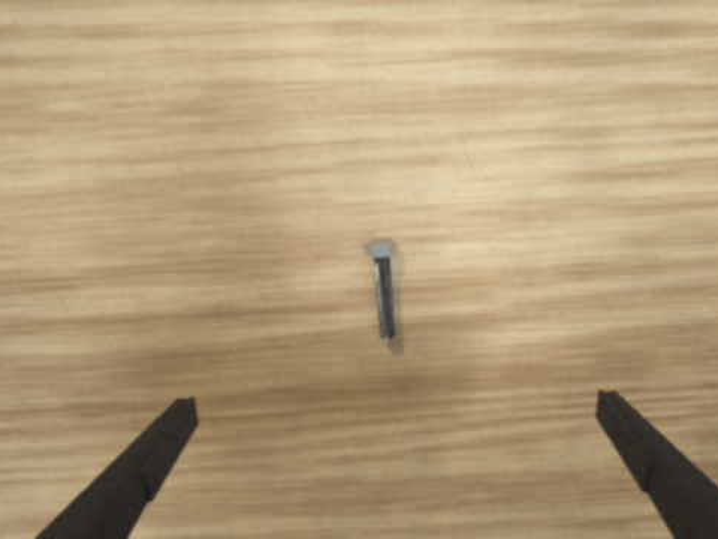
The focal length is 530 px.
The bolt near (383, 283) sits 9.5 in from the camera.
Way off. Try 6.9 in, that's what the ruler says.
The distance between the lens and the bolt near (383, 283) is 6.9 in.
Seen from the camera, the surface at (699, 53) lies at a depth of 6 in.
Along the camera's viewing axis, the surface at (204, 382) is 7.9 in out.
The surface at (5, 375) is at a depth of 8 in.
